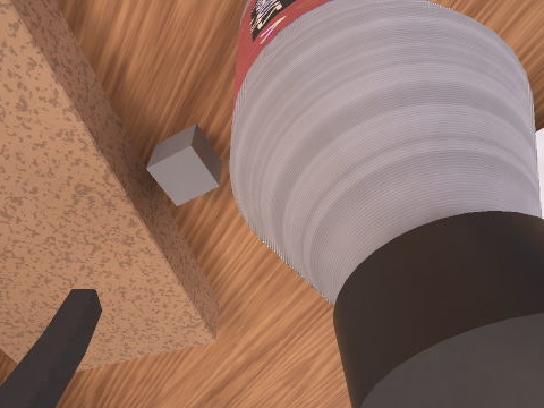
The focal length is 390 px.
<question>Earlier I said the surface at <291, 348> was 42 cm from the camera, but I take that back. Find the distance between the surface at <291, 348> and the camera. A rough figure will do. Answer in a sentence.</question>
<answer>It's roughly 29 cm from the lens.</answer>
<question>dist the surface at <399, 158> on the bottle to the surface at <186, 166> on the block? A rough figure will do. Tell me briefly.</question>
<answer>Roughly 13 cm.</answer>
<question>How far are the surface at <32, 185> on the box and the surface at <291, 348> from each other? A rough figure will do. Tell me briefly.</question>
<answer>About 21 cm, straight-line.</answer>
